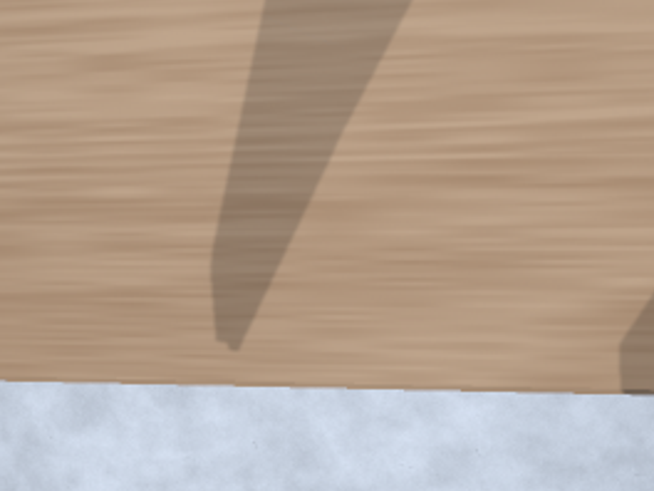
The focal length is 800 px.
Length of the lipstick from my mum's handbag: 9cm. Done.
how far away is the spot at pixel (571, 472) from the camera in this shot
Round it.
81cm
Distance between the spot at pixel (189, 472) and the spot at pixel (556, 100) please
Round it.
82cm
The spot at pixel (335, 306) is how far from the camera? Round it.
15cm
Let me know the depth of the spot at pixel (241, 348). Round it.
15cm
